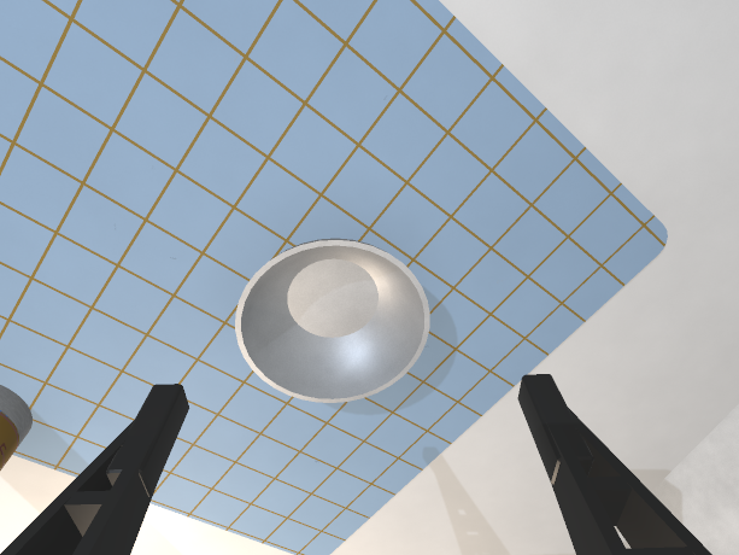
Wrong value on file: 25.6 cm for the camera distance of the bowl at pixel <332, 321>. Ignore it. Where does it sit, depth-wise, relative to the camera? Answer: 27.9 cm
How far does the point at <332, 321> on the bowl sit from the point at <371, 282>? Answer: 3.5 cm
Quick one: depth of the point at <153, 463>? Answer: 10.5 cm
